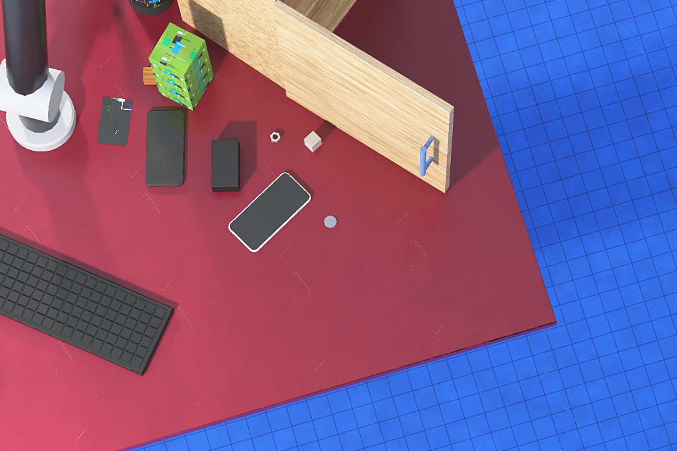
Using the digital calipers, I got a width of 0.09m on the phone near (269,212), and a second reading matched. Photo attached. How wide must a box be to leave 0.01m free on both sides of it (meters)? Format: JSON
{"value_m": 0.11}

